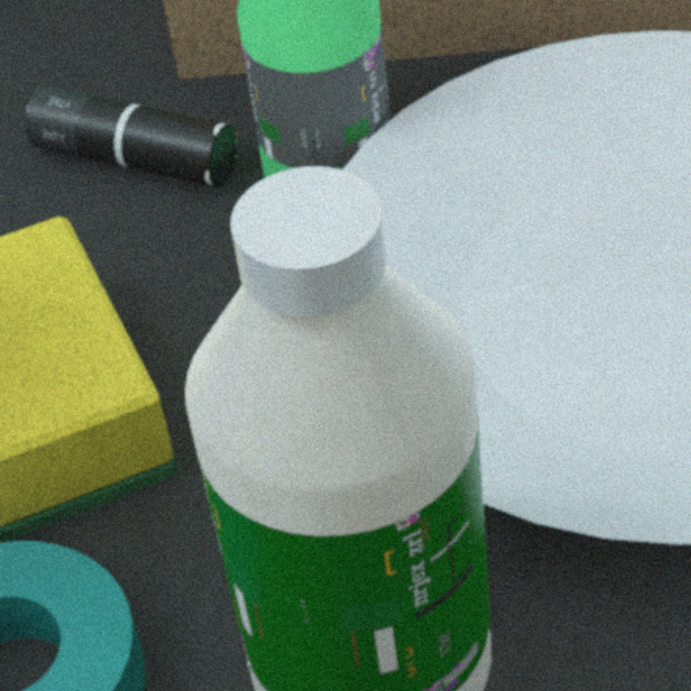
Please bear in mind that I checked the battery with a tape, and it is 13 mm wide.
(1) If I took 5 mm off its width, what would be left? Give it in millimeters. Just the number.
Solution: 8
